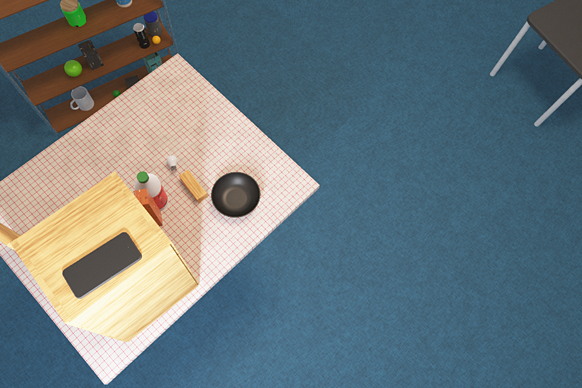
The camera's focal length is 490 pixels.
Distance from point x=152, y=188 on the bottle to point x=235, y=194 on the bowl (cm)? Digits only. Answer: 26.1
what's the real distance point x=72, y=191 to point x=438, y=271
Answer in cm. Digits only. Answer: 167.9
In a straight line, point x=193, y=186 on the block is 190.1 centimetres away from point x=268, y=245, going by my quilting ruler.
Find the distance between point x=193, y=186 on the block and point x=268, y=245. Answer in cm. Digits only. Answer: 190.1
